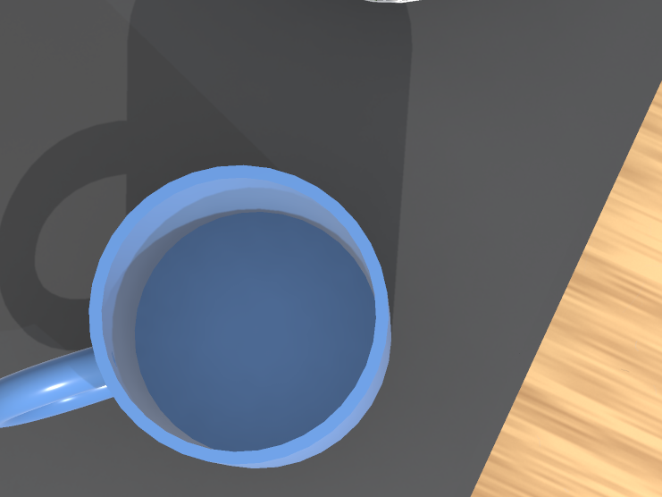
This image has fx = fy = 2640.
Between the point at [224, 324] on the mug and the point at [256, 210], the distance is 0.031 m.
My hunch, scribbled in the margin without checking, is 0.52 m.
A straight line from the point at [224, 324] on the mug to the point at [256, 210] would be 0.031 m long.
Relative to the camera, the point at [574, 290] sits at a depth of 1.14 m.
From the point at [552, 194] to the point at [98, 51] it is 0.128 m.
